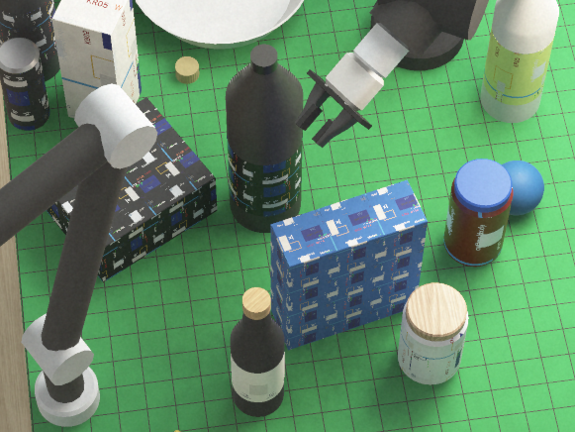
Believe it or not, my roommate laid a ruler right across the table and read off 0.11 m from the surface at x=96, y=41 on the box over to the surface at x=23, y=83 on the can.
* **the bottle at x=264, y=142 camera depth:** 1.91 m.
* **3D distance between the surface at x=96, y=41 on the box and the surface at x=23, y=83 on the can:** 0.11 m.
